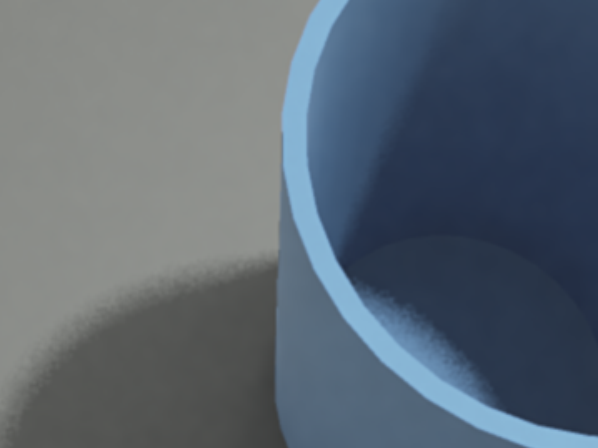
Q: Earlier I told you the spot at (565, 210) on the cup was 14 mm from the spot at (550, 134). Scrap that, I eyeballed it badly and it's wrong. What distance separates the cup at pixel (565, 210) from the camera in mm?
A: 392 mm
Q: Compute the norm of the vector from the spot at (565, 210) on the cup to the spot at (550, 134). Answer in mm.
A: 19 mm
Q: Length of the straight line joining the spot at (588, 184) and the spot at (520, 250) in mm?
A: 27 mm
